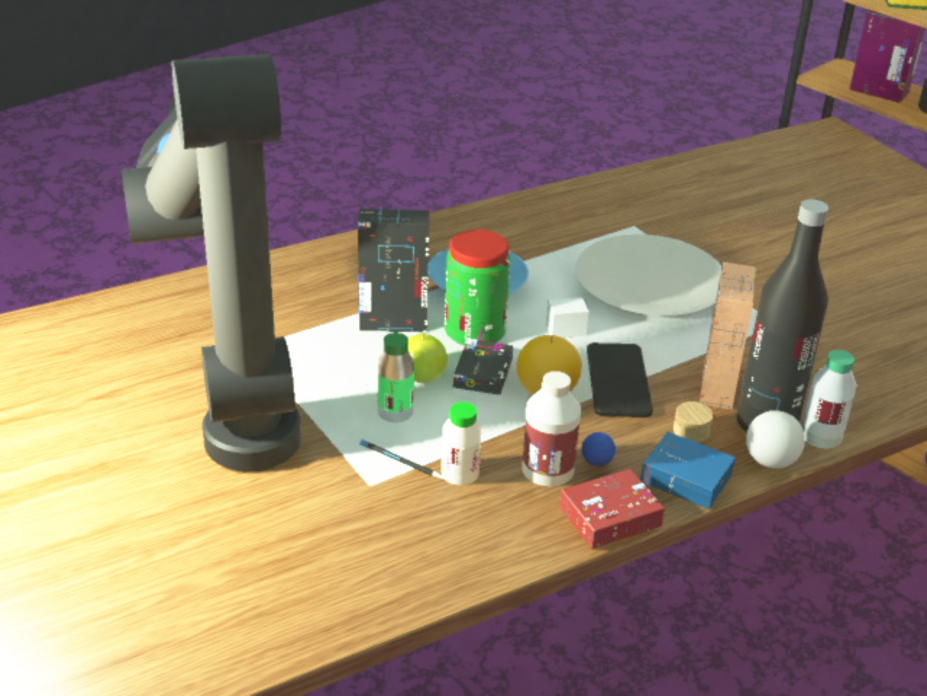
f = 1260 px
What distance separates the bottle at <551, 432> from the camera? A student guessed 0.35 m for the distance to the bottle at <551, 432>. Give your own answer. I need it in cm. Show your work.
Real span: about 5.8 cm
Opposite edges: (526, 426), (578, 430)
Span in pixels = sqrt((578 - 526)^2 + (430 - 426)^2) = 52 px
Depth = focal length * real span / span in pixels = 1260 * 5.8 / 52 = 140.5 cm
